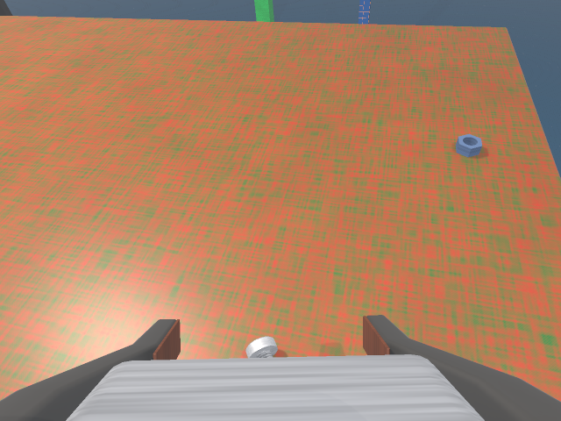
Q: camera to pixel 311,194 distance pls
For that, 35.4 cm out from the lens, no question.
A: You said it's 35.4 cm.
